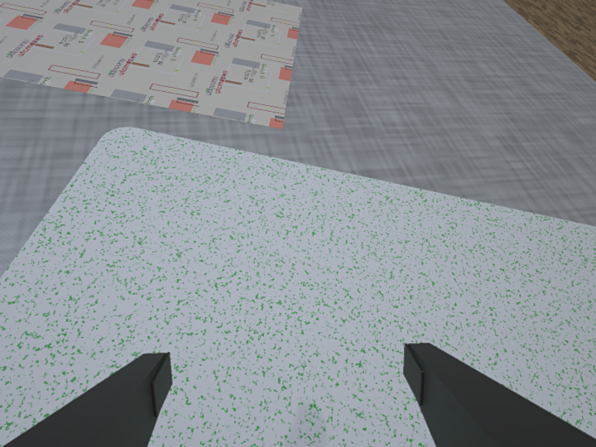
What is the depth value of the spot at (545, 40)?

47.2 centimeters.

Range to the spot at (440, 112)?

The depth is 33.6 centimeters.

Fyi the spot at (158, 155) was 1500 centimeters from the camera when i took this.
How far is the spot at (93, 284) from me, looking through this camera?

I'd estimate 19 centimeters.

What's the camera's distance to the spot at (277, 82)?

Approximately 32.4 centimeters.

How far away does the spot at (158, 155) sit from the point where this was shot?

1500 centimeters can't be right. It looks like about 25 centimeters.

